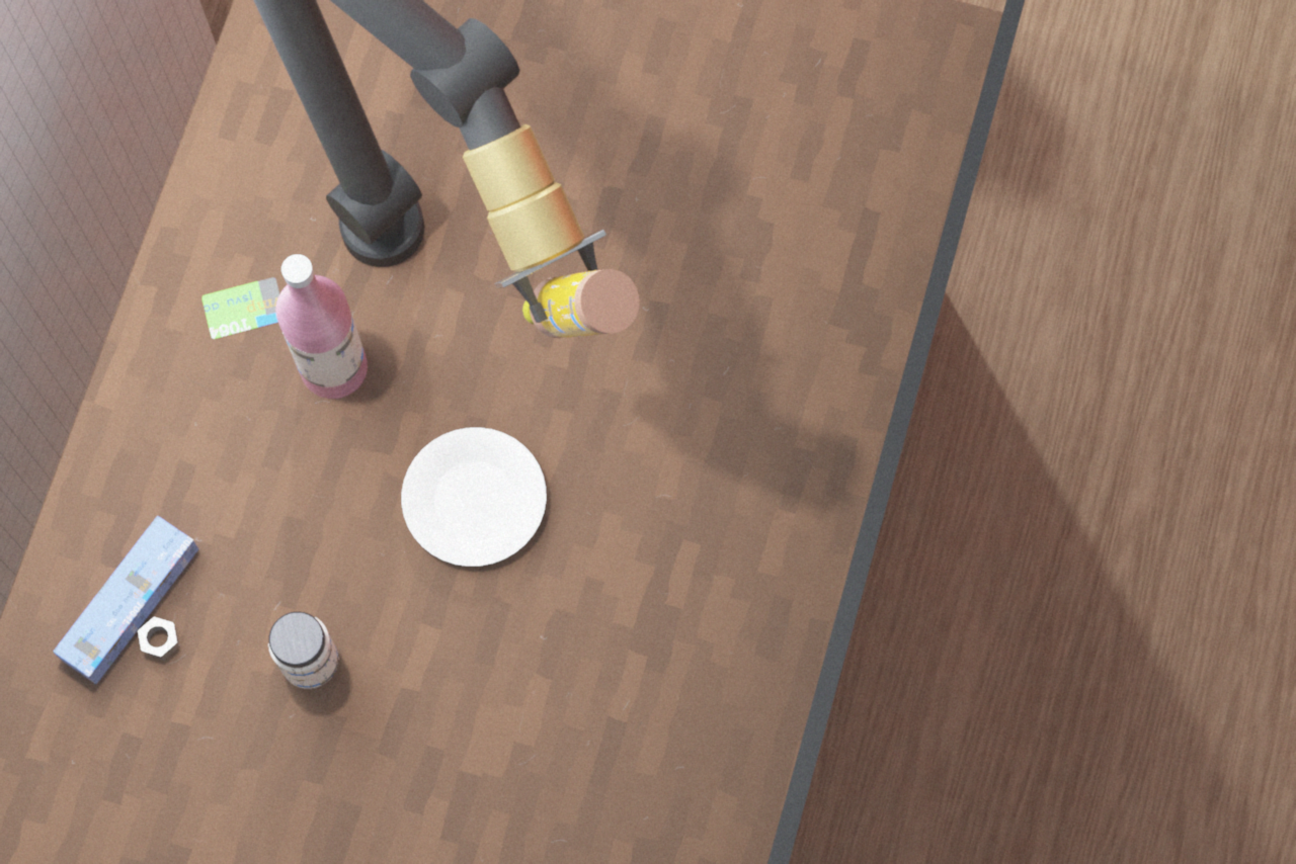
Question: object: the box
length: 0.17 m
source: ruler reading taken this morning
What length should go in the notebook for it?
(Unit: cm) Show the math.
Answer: True span: about 17.0 cm (your figure)
There's nothing to calculate: the length is 17.0 cm.
